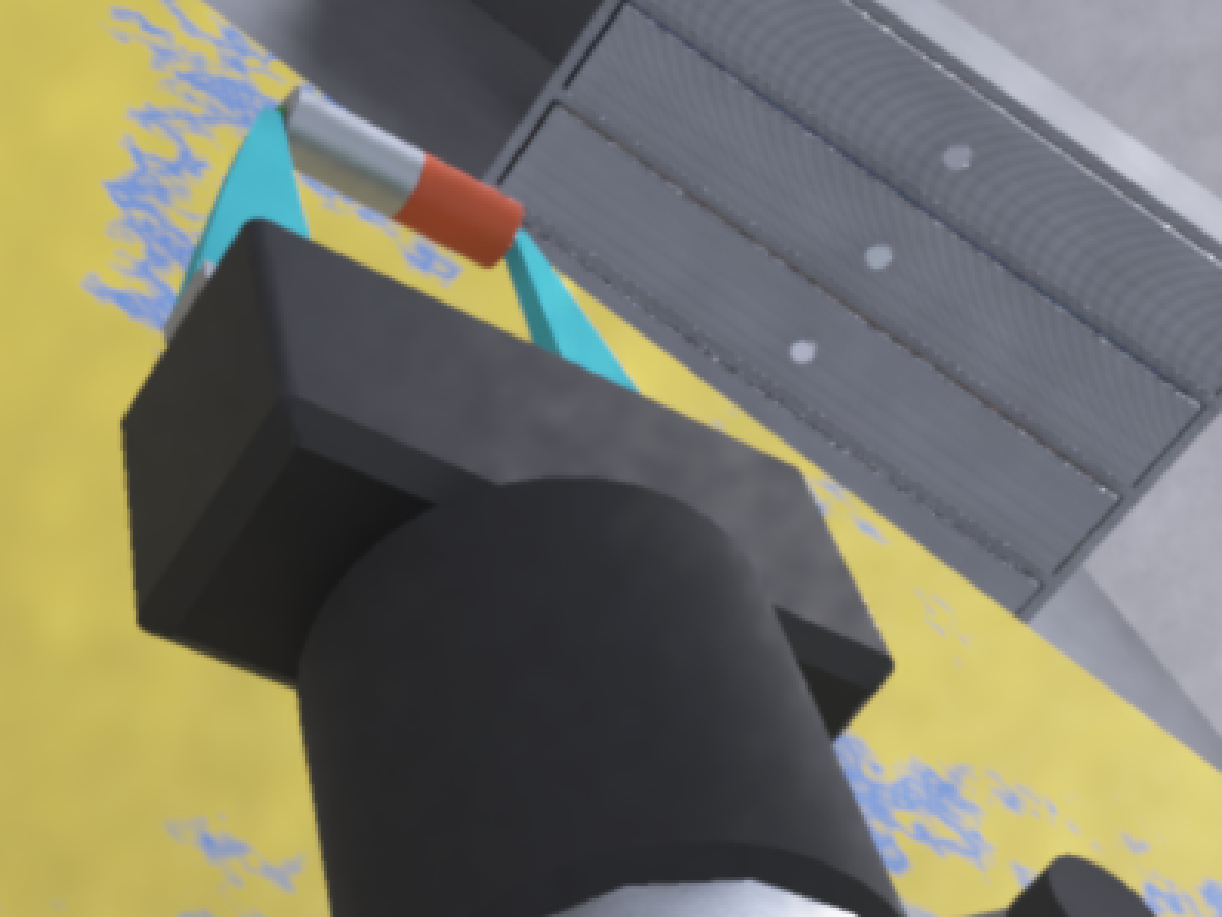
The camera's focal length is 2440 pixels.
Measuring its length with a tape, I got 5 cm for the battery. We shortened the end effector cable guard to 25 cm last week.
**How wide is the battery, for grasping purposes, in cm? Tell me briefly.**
1.4 cm wide.

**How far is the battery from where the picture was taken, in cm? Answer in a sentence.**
That's 45.6 cm.

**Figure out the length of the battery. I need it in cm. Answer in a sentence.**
The answer is 5 cm.

